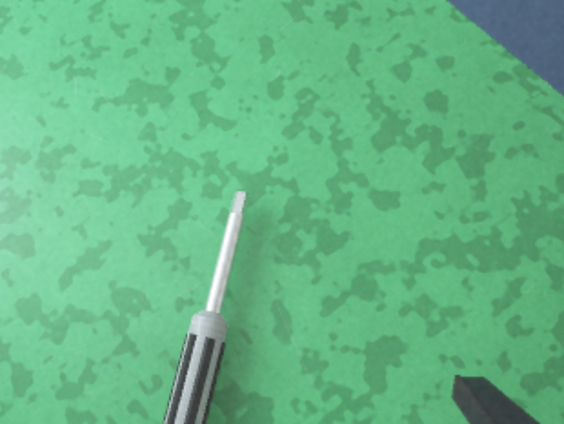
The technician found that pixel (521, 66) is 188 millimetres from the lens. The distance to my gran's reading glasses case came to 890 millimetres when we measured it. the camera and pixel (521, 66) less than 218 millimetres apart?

Yes.

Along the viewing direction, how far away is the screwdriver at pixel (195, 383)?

142 millimetres.

